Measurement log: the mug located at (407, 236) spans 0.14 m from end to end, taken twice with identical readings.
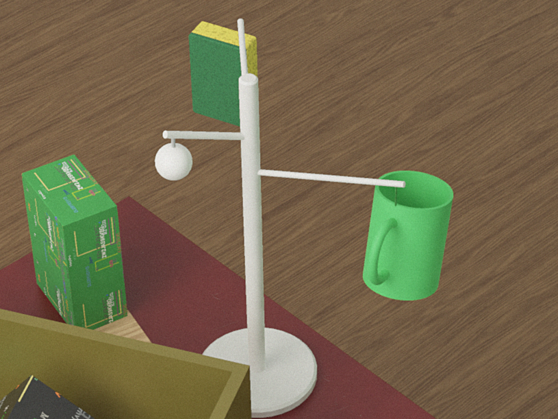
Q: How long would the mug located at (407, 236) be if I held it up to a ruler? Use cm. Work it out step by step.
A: Real span ≈ 14.0 cm (as stated)
There's nothing to calculate: the length is 14.0 cm.
